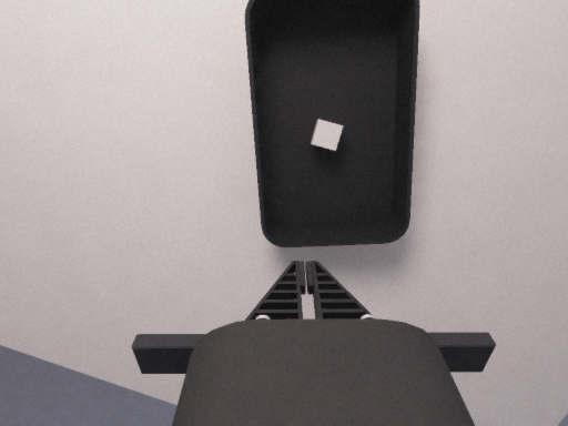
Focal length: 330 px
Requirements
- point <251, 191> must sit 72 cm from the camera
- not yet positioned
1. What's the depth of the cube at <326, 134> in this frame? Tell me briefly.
The distance between the lens and the cube at <326, 134> is 32.5 cm.
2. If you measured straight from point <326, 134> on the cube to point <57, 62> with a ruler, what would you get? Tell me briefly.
Taking depth into account, point <326, 134> on the cube and point <57, 62> are 29.1 cm apart.
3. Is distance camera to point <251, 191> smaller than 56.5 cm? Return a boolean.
true
